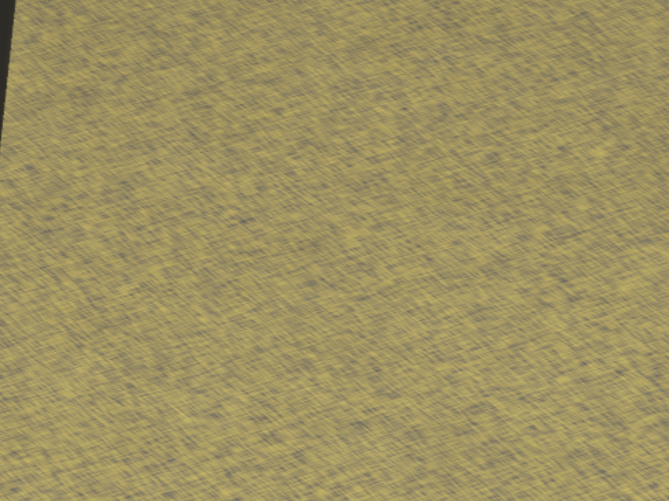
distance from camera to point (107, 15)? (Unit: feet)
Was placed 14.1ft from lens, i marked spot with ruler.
14.1ft

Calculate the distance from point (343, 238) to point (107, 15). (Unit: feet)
about 1ft

